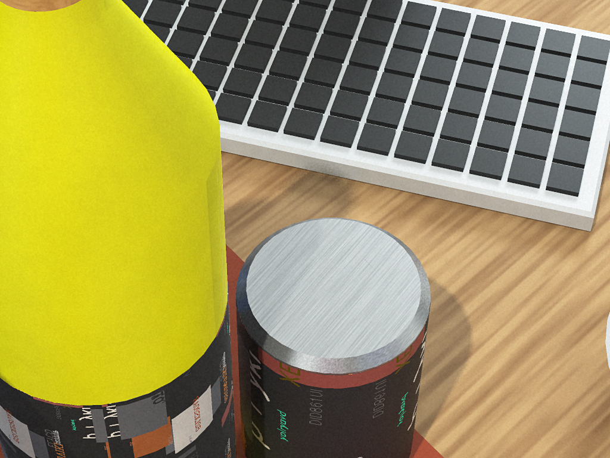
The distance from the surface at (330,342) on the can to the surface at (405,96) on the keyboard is 24.2 centimetres.
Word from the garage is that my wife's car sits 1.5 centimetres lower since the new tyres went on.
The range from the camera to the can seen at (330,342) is 53.3 centimetres.
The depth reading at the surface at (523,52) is 76.6 centimetres.
